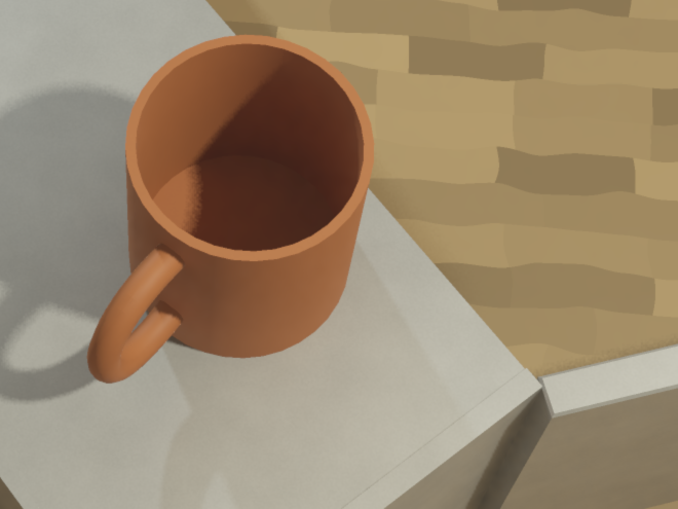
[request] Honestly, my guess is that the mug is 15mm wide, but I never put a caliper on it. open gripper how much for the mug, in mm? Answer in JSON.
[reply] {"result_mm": 68}
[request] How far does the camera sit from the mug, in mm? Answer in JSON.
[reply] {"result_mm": 686}
